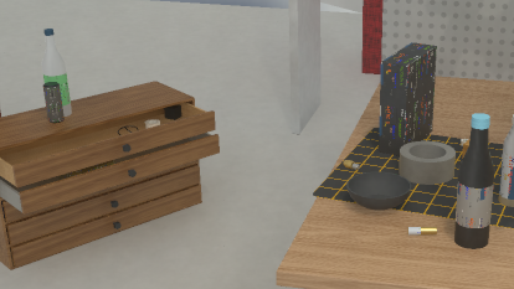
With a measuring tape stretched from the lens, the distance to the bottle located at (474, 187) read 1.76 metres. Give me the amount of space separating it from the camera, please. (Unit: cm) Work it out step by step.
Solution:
Distance from the camera = 176.0 cm (from the question)
So the depth is 176.0 cm.
